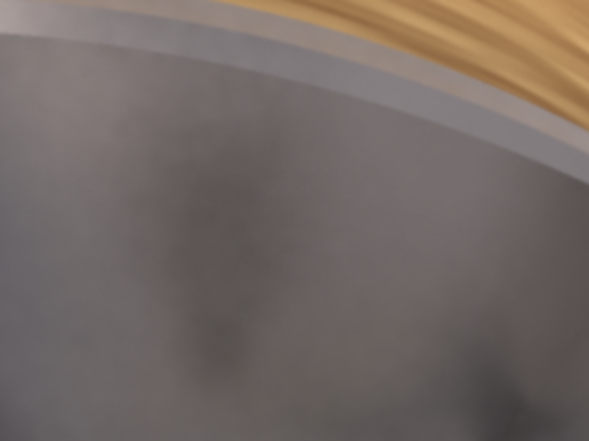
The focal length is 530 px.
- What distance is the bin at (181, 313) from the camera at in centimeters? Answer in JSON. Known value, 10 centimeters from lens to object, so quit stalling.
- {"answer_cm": 10}
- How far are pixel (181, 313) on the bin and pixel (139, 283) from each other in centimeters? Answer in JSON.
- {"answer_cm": 1}
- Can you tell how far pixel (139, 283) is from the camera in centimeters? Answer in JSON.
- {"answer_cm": 9.6}
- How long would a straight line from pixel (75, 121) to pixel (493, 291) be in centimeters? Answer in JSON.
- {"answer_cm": 8.8}
